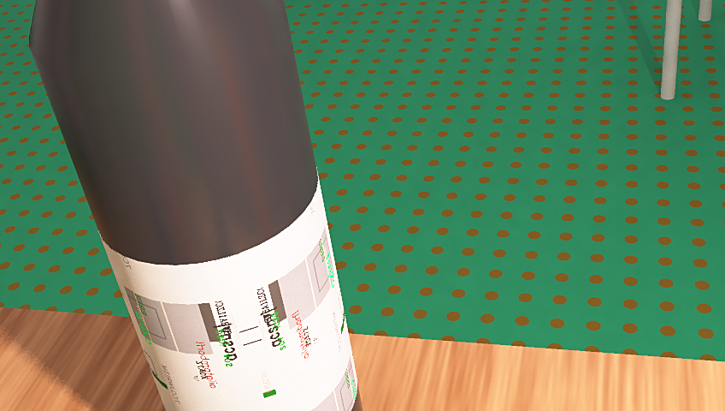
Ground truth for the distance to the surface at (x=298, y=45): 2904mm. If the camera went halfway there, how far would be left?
1452mm
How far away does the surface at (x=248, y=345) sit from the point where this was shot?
434mm
